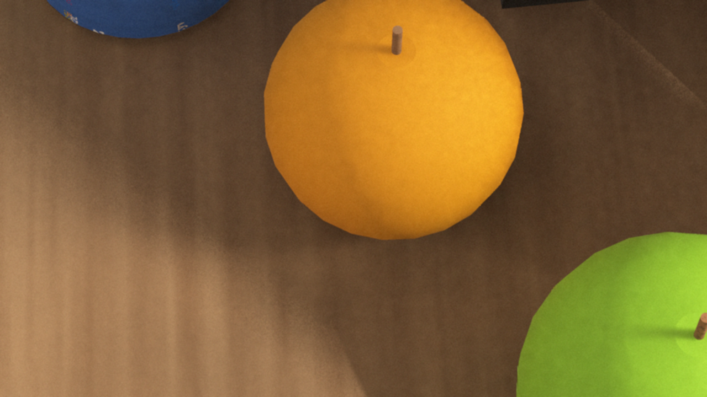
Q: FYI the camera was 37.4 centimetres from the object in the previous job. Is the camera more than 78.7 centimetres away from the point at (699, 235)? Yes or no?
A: No
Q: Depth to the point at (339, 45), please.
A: Approx. 54.1 centimetres
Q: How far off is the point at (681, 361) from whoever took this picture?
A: Approx. 49.2 centimetres
